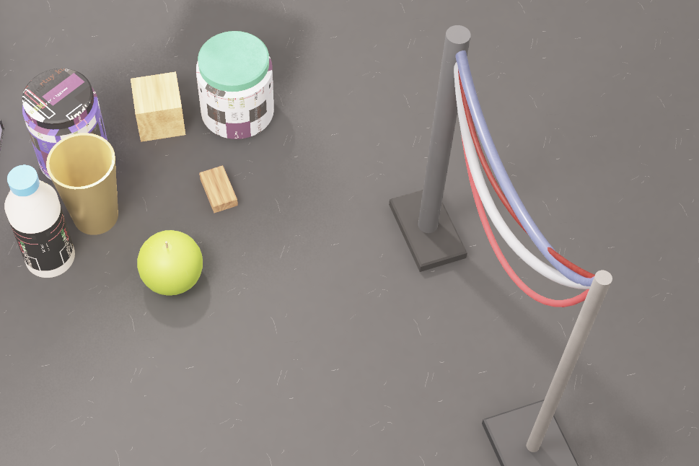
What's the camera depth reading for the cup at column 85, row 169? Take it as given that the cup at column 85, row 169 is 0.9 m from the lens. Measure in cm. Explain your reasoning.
Distance ~ 90.0 cm (your figure)
Answer: 90.0 cm
